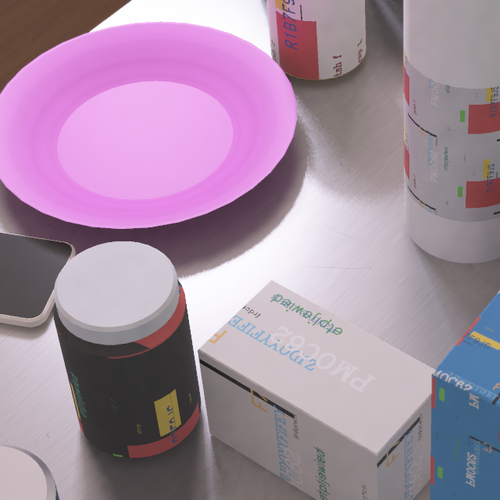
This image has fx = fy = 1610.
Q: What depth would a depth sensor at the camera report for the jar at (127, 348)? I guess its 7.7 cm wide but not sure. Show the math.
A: Real span ≈ 7.5 cm
Edges: (65, 364), (190, 335)
Apparent span = √((190 - 65)² + (364 - 335)²) = 128 px
Distance from the camera = focal length · real span / apparent span = 1610 · 7.5 / 128 = 94.3 cm
